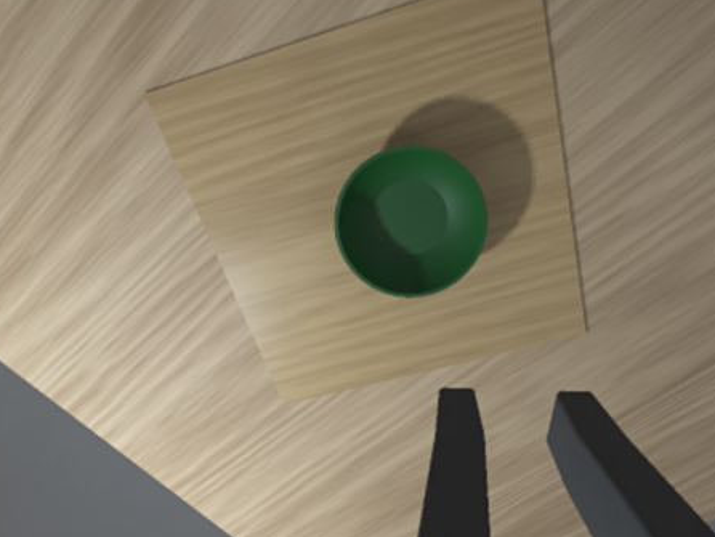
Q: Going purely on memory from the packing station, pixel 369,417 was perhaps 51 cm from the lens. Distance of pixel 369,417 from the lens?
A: 42.5 cm
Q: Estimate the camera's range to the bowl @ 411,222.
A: 35.8 cm
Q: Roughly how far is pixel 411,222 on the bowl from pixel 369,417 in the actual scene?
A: 19 cm
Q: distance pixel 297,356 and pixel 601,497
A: 34.2 cm
